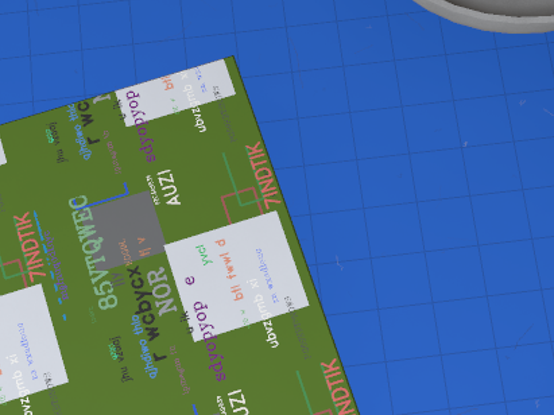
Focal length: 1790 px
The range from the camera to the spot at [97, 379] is 681 millimetres.
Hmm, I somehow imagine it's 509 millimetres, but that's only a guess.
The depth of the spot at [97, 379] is 681 millimetres.
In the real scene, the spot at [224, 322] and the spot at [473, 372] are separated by 111 millimetres, point to point.
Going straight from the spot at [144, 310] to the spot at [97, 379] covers 32 millimetres.
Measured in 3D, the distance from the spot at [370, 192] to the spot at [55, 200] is 138 millimetres.
